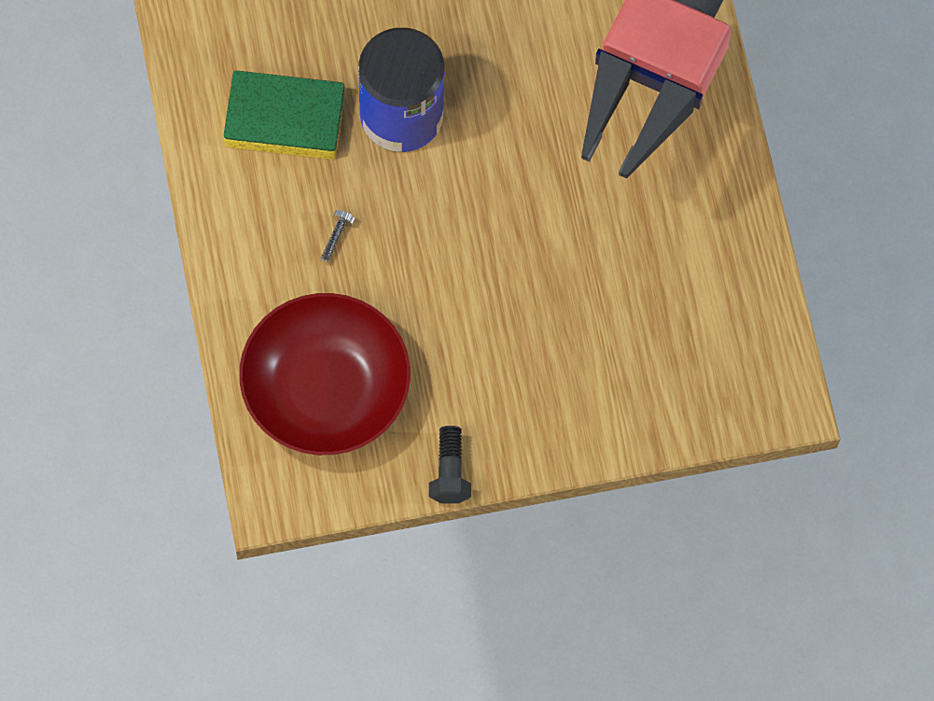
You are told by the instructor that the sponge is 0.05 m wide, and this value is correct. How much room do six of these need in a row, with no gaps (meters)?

0.3 m

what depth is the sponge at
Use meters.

approximately 2.13 m

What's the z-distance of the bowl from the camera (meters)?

approximately 2.1 m

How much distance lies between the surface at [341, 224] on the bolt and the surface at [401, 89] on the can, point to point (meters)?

approximately 0.1 m

